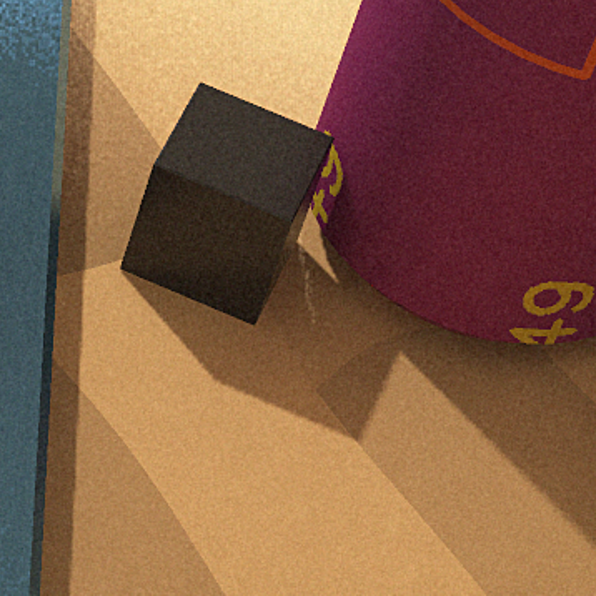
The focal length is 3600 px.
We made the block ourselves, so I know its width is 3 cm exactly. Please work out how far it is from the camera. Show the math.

Physical size ≈ 3.0 cm, as given
Edges: (152, 172), (298, 233)
Size in the image = √((298 - 152)² + (233 - 172)²) = 158 px
Depth = focal length · physical size / size in the image = 3600 · 3.0 / 158 = 68.4 cm
